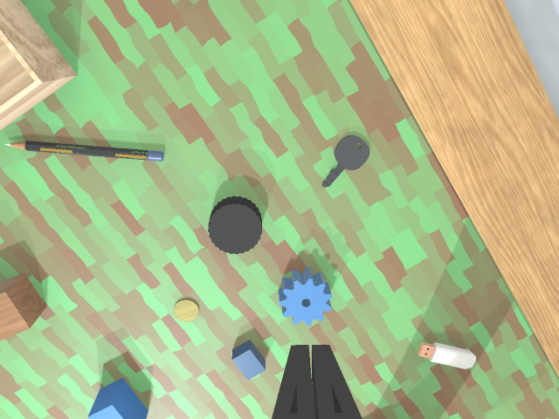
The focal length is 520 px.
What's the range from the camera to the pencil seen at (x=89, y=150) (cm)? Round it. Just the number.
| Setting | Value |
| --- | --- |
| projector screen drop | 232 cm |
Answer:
39
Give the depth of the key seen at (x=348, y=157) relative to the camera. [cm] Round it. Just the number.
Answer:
41
